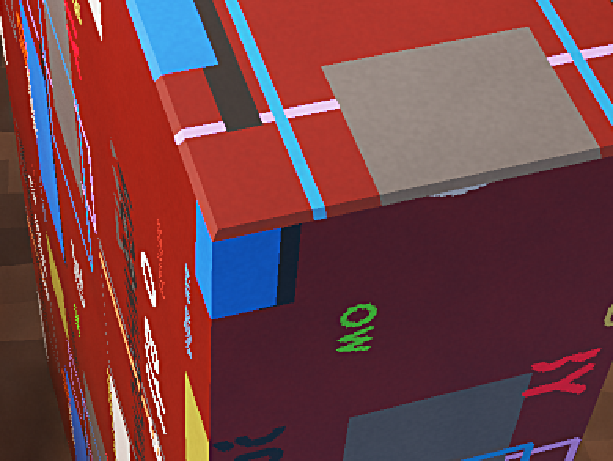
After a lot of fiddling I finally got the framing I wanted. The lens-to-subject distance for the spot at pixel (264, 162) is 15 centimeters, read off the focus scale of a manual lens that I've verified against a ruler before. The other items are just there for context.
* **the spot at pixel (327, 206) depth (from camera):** 14.7 centimeters
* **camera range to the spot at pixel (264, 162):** 15 centimeters
